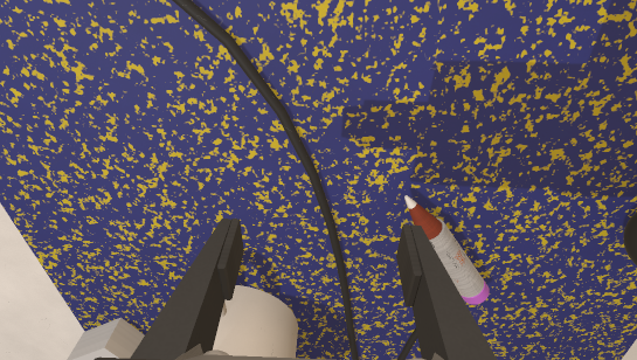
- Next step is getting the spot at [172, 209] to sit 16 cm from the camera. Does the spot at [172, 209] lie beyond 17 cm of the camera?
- Yes
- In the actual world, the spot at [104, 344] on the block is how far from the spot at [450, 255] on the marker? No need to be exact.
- 24 cm
